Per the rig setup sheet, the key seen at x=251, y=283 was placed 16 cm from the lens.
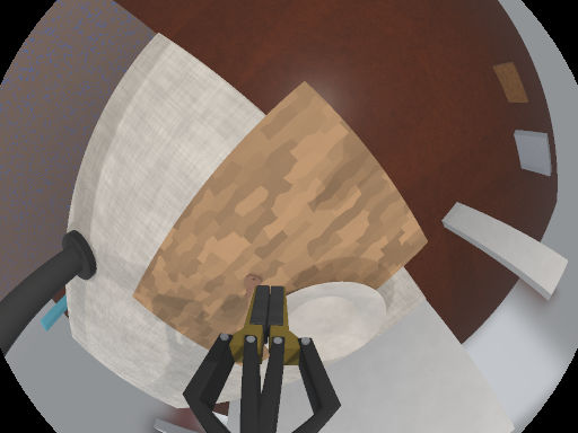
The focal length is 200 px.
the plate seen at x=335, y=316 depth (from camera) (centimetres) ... 18
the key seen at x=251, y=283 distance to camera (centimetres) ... 16
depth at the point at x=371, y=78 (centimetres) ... 66
